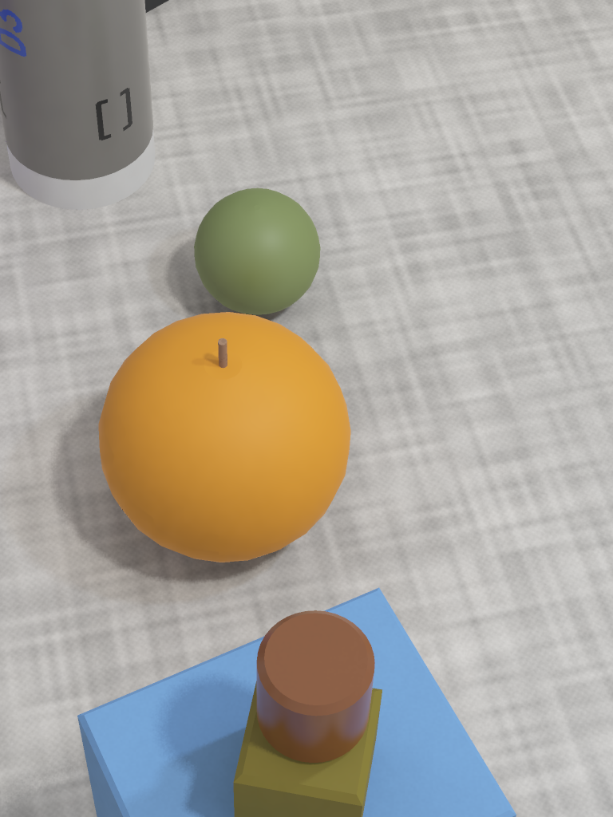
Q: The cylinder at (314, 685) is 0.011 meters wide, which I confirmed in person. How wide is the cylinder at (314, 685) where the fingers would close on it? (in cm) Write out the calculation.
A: True size ≈ 1.1 cm (your figure)
There's nothing to calculate: the width is 1.1 cm.
